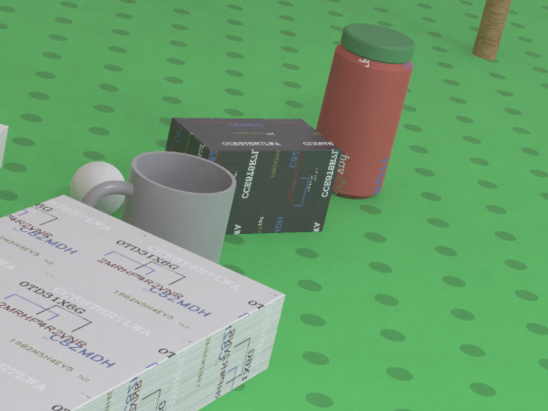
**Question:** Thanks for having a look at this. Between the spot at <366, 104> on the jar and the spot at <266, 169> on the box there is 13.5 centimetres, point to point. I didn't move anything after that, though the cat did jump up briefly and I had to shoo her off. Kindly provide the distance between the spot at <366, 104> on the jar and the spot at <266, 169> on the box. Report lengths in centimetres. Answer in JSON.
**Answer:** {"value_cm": 13.5}

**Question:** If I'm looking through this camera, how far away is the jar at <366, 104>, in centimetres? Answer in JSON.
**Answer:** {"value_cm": 140.4}

